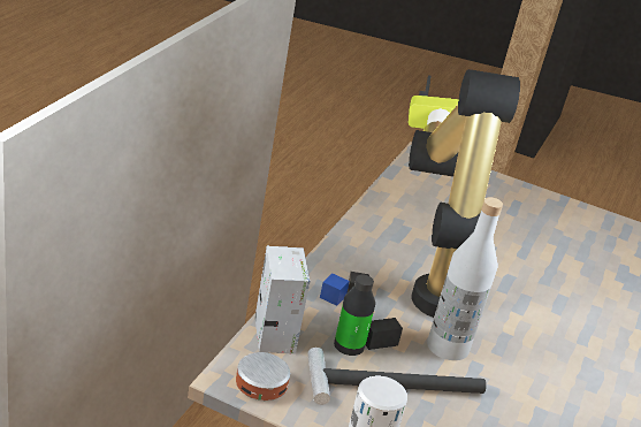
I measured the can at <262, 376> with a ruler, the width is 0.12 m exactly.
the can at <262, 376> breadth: 0.12 m
